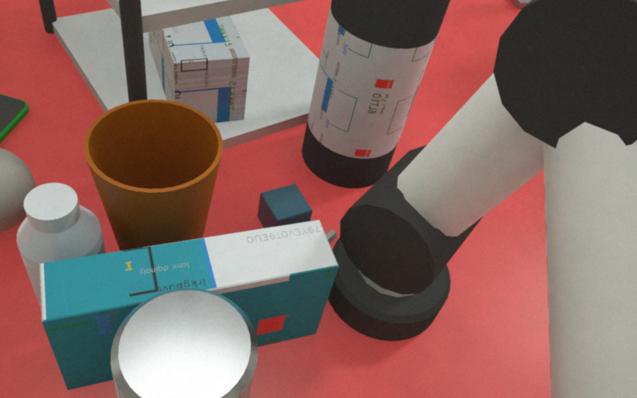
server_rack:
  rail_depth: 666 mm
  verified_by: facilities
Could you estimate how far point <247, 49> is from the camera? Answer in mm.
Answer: 638 mm
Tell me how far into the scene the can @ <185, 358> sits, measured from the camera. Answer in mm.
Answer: 288 mm
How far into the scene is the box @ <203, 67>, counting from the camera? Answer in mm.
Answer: 496 mm
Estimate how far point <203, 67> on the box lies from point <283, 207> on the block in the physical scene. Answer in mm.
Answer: 142 mm
